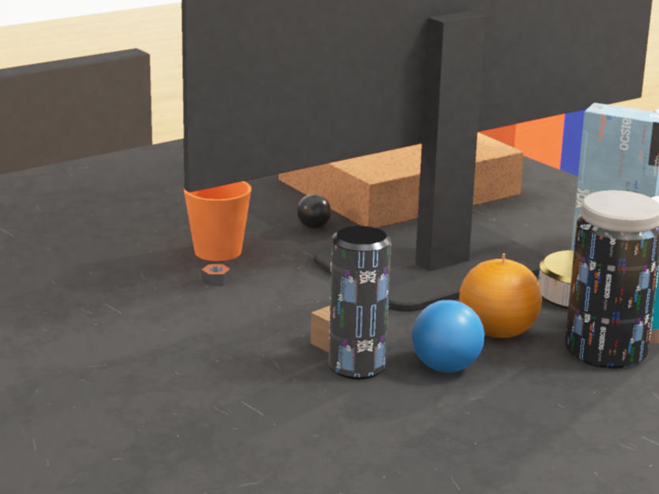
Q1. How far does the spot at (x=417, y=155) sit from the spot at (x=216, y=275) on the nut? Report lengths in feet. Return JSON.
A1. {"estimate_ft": 1.2}

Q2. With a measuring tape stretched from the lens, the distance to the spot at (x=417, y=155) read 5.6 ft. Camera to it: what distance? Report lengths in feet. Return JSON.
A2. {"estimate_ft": 5.6}

